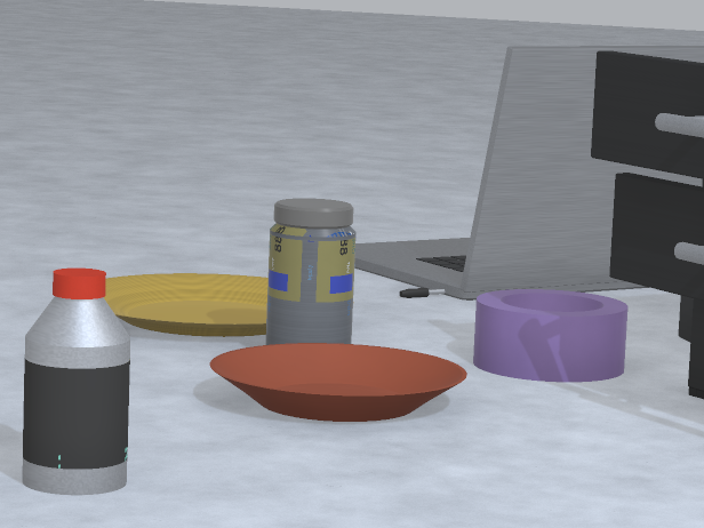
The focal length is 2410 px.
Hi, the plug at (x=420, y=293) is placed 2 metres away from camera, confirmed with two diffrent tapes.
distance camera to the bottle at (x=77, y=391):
1.3 metres.
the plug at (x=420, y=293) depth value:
2 metres.
